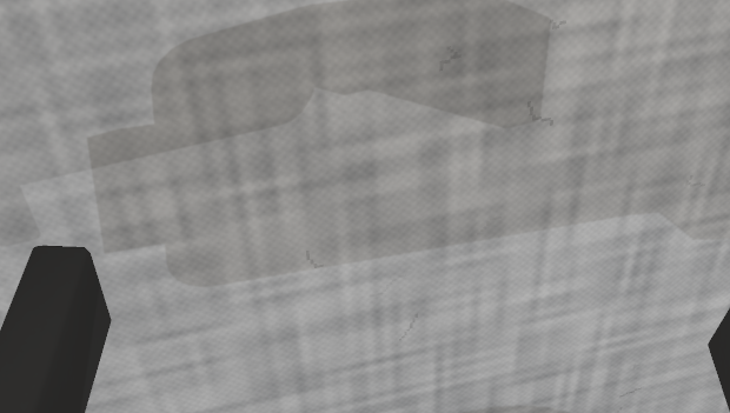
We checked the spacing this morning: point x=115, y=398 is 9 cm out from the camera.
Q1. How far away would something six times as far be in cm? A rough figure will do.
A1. 54 cm

